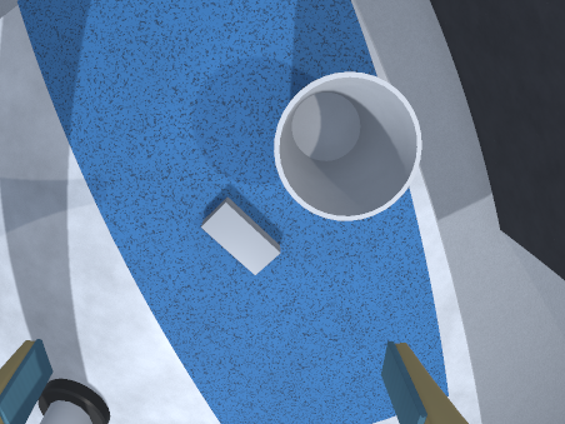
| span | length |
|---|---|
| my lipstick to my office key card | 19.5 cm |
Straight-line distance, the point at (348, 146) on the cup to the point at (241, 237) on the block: 11.2 cm.
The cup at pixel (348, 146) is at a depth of 32.2 cm.
